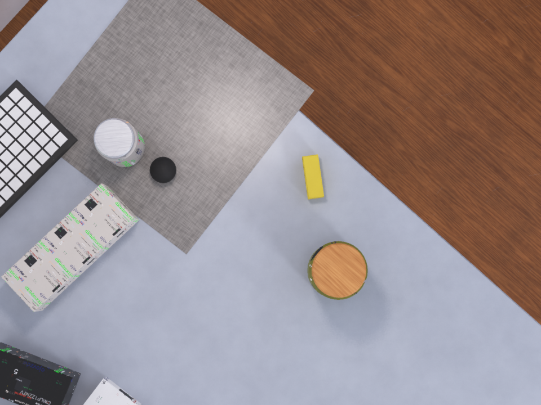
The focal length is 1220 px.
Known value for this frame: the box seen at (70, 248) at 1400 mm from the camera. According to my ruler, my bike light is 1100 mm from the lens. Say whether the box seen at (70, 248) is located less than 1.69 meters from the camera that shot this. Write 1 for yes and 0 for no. 1
